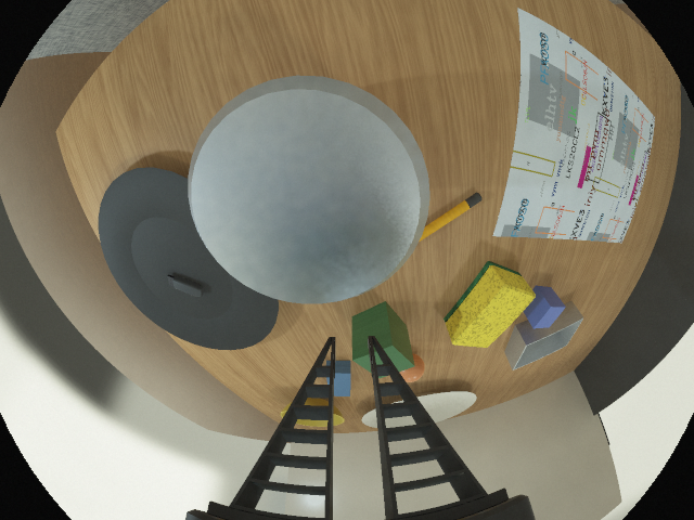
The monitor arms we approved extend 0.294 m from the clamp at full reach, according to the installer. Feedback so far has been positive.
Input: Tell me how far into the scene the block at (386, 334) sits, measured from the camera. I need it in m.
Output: 0.203
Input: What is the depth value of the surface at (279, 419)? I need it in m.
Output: 0.511
